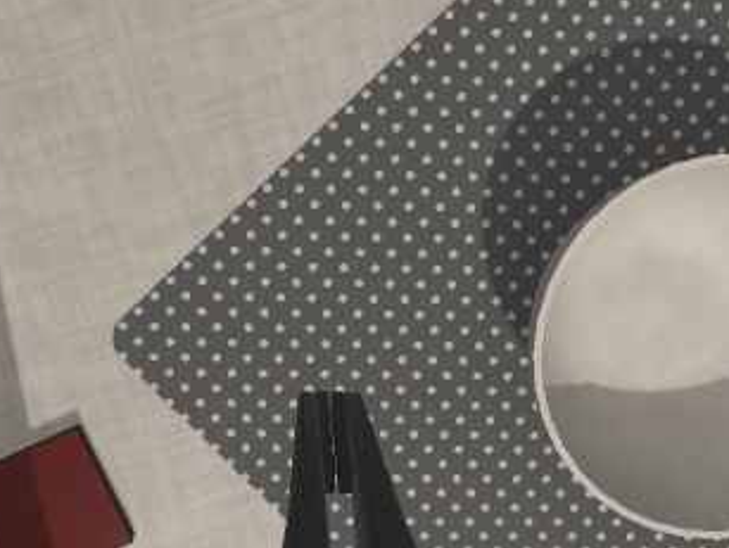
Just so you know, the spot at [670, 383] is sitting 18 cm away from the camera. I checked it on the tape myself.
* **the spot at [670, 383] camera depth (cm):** 18
